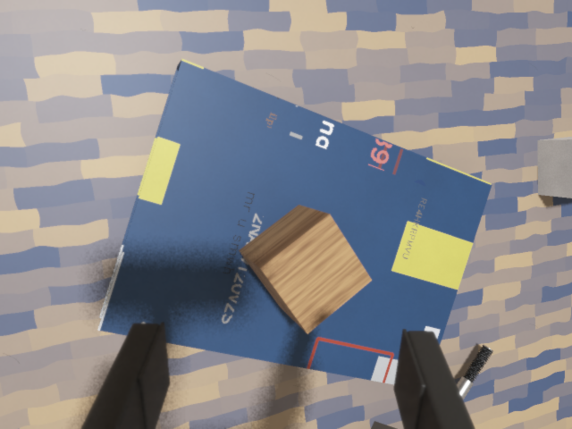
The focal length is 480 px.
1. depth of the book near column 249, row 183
0.229 m
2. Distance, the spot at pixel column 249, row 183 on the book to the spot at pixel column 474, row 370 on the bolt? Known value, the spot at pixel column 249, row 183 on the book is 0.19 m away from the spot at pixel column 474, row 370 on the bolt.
0.19 m
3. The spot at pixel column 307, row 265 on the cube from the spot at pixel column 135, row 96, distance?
0.114 m
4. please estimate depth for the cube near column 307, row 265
0.205 m
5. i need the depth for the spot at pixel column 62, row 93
0.216 m
